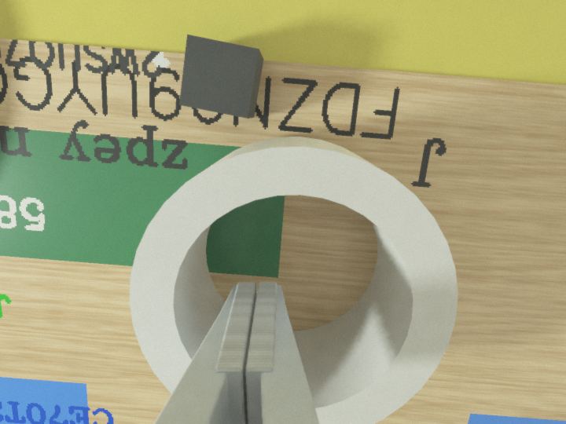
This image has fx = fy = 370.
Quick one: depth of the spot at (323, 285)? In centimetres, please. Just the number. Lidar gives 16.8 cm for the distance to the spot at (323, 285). 16.8
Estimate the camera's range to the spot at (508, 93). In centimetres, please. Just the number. 14.6
